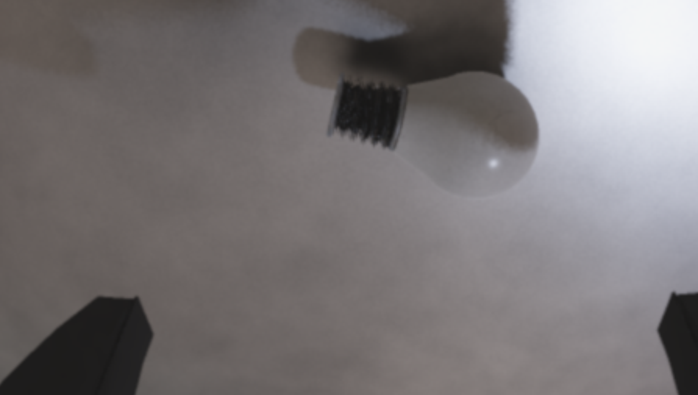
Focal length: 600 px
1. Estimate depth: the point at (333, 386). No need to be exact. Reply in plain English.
I'd say 21 centimeters.
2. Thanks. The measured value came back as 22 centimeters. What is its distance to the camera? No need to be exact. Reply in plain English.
It's 22 centimeters away.
